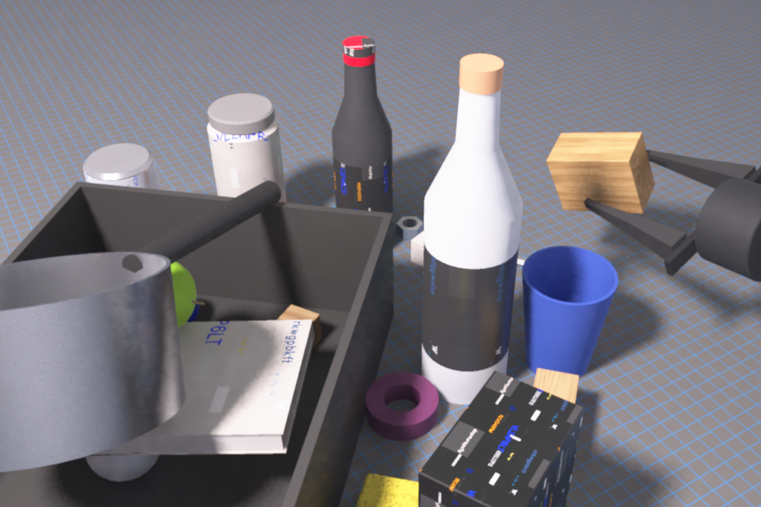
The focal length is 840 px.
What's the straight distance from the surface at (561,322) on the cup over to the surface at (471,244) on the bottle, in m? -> About 0.125m
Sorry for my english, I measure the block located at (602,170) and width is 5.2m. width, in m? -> Roughly 0.065m. The 5.2m figure must have the wrong number or unit.
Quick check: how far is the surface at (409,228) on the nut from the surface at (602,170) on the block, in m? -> About 0.238m
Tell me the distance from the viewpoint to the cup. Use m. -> About 0.701m
